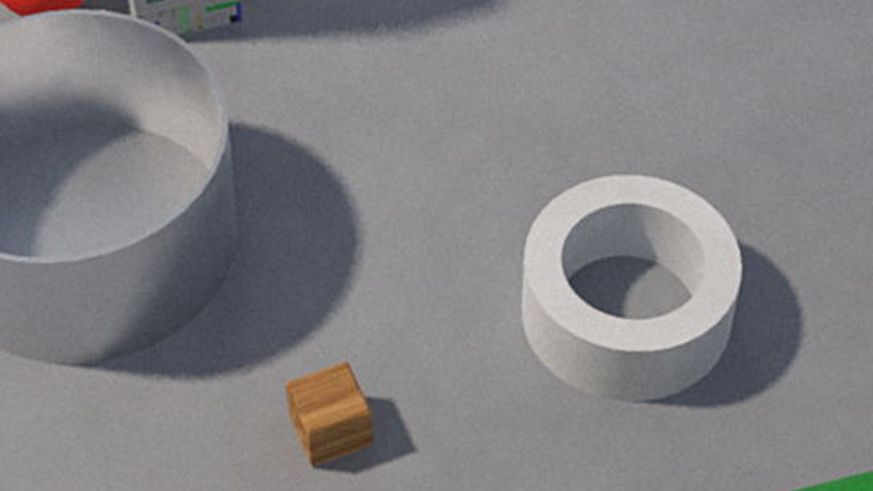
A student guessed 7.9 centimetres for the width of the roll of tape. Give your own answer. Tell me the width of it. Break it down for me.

Distance from the camera ≈ 106.4 cm
Endpoints: (523, 275), (735, 301)
Span in pixels = sqrt((735 - 523)^2 + (301 - 275)^2) = 214 px
Focal length ≈ 2040 px
Physical span = distance from the camera * span in pixels / focal length = 106.4 * 214 / 2040 = 11.2 cm
